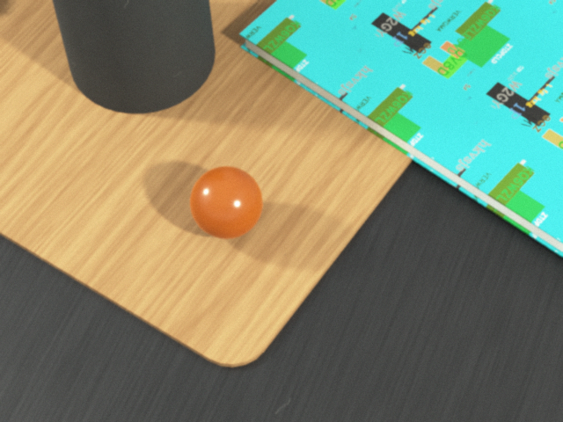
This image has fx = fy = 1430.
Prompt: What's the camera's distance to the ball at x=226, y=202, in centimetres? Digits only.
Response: 58.9

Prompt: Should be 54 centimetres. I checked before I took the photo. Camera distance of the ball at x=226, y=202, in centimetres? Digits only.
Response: 54

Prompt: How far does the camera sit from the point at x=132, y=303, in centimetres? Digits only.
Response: 54.7

